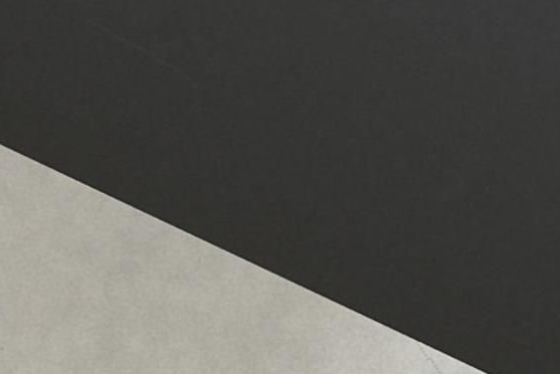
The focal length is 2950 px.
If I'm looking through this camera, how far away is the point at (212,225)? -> 9.8 in
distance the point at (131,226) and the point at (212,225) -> 14.3 in
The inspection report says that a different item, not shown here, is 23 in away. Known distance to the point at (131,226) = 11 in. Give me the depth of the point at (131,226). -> 11 in
